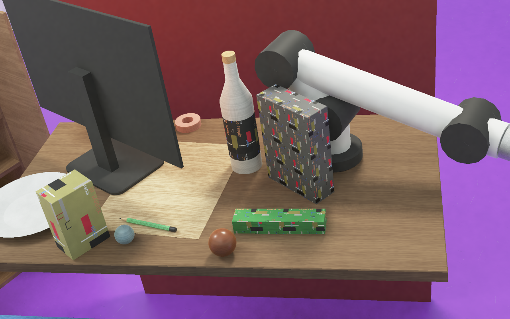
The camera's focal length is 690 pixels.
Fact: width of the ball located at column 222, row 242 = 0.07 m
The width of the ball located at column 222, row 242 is 0.07 m.
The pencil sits 1.9 m from the camera.
